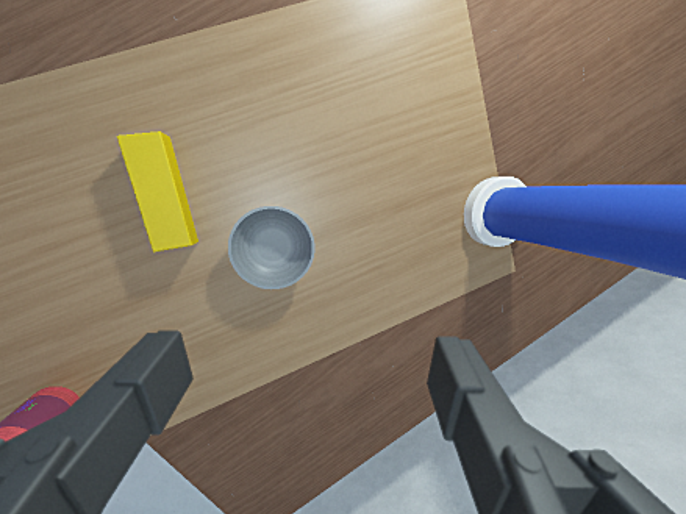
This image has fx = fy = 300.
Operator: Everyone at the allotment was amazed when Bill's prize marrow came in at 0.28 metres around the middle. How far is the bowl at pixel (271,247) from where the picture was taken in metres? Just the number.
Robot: 0.339
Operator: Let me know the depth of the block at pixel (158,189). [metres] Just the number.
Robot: 0.28
